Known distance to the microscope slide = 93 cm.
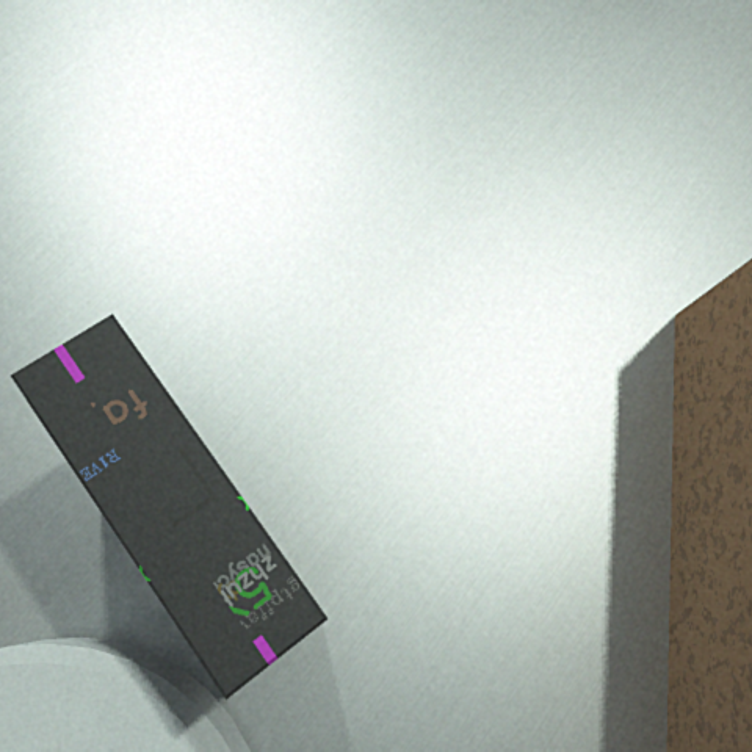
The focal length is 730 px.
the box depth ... 15 cm.
